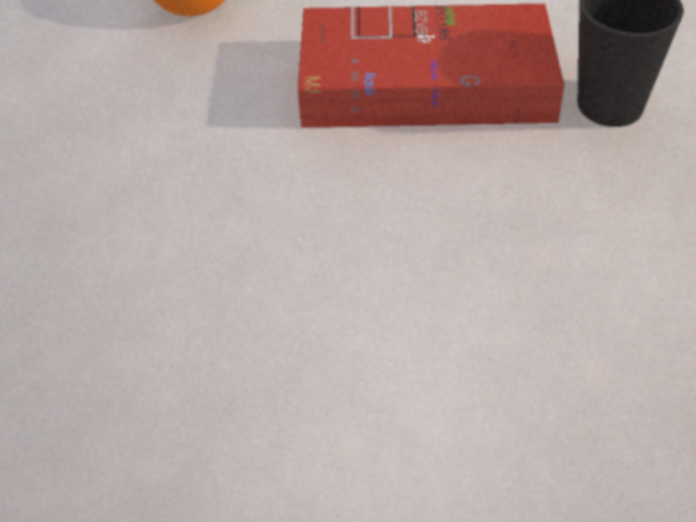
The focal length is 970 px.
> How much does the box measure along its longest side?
17.8 cm.
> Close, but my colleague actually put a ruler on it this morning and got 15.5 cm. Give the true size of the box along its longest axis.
15.5 cm.
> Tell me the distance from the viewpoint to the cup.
53.8 cm.
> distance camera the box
57.7 cm.
